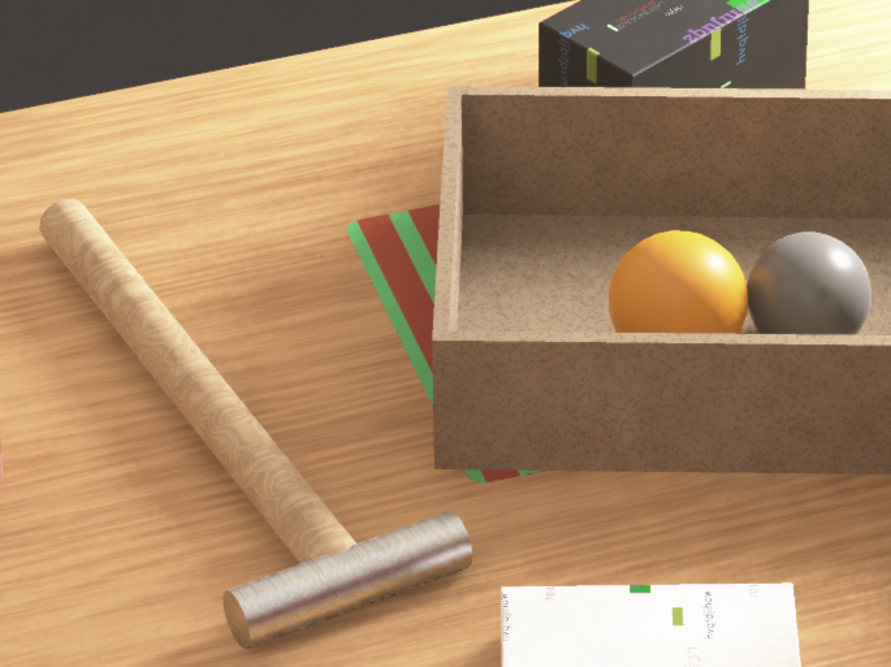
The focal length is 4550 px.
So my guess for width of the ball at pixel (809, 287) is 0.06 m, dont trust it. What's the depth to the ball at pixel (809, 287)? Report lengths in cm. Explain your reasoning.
Actual size ≈ 5.7 cm
Opposite edges: (747, 284), (869, 284)
Size in pixels = 869 - 747 = 122 px
Distance = focal length · actual size / size in pixels = 4550 · 5.7 / 122 = 212.6 cm
